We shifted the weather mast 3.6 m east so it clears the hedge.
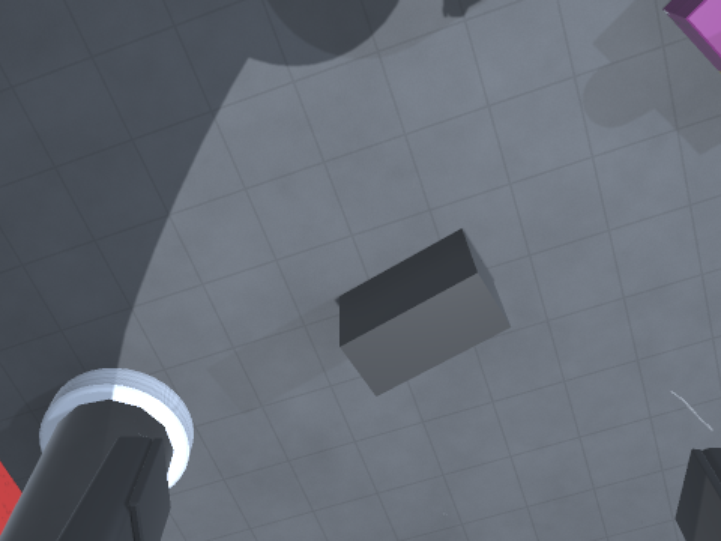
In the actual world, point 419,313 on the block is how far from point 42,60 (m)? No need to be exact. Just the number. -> 0.23
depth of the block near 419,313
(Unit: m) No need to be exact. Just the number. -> 0.4
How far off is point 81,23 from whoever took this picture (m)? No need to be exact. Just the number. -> 0.39
